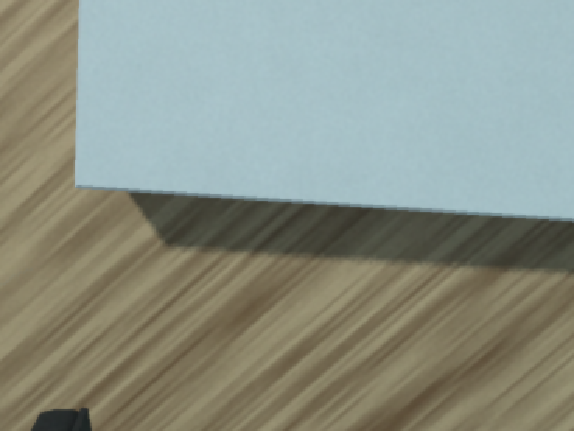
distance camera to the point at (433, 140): 18 centimetres.
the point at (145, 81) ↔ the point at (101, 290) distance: 6 centimetres.
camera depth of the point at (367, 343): 22 centimetres.
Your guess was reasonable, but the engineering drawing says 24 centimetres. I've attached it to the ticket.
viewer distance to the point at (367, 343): 24 centimetres.
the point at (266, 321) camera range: 24 centimetres.
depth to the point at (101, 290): 24 centimetres.
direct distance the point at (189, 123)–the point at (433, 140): 5 centimetres.
